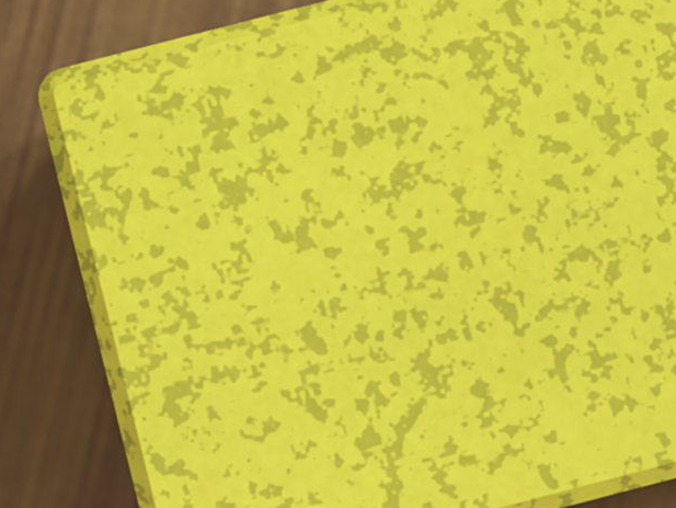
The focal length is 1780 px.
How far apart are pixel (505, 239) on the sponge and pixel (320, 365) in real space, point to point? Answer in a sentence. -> Measured point to point, pixel (505, 239) on the sponge and pixel (320, 365) are 25 millimetres apart.
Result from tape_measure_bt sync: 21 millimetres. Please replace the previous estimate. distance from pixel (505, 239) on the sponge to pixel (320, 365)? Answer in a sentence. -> The Euclidean distance from pixel (505, 239) on the sponge to pixel (320, 365) measures 21 millimetres.
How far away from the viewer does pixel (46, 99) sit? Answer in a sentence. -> The camera depth at pixel (46, 99) is 168 millimetres.
